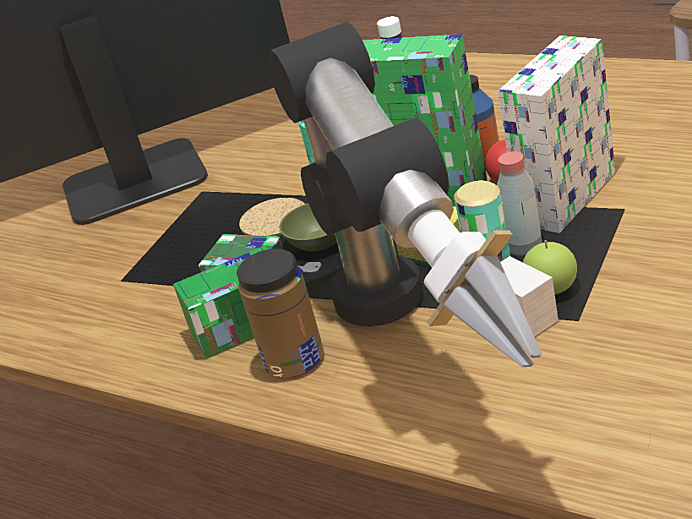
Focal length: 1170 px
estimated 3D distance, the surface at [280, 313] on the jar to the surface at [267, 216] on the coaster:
0.39 m.
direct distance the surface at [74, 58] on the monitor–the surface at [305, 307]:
0.63 m.
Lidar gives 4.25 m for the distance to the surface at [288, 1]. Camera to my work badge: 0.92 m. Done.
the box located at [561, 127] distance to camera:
1.43 m.
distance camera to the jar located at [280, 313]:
1.3 m.
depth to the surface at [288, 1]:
4.25 m.
